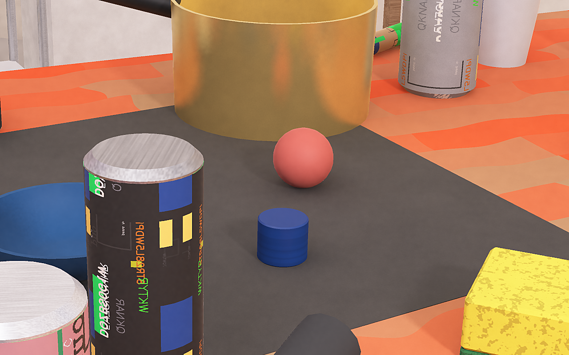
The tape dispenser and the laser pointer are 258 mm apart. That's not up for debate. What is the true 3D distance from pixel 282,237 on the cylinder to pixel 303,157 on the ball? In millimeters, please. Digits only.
113
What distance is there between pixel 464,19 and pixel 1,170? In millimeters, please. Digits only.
414
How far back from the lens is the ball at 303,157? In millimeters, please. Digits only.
806
